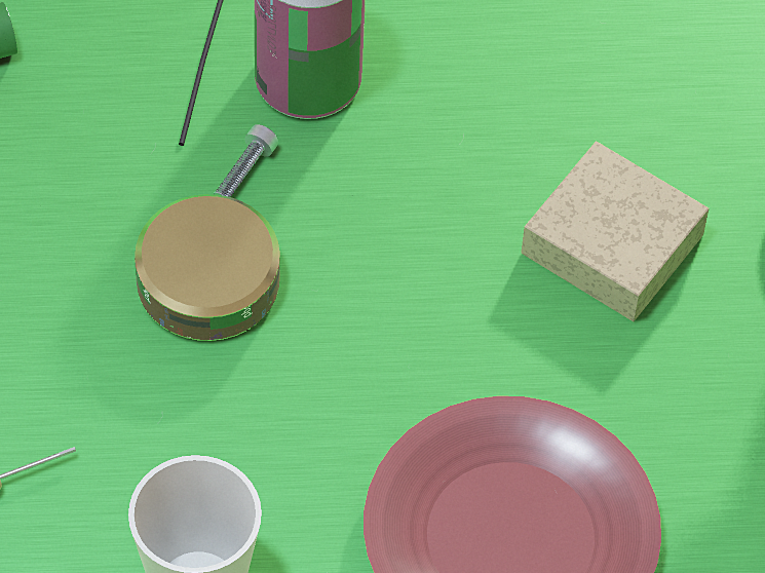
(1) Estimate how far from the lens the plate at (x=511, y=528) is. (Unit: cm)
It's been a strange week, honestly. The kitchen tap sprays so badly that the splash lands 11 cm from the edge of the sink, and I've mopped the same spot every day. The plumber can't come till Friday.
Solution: around 189 cm
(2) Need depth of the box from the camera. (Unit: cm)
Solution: around 195 cm
